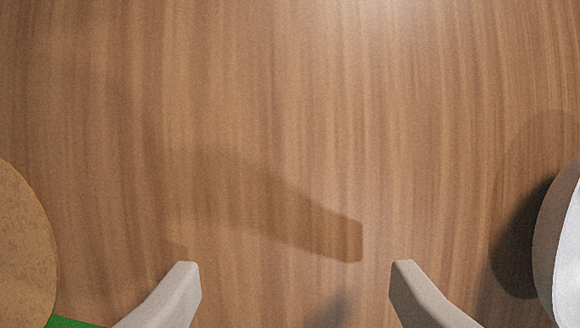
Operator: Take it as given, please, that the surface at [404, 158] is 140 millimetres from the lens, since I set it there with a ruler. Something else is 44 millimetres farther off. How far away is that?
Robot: 184 millimetres
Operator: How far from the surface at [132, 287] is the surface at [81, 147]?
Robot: 57 millimetres
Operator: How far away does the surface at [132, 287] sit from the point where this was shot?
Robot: 122 millimetres
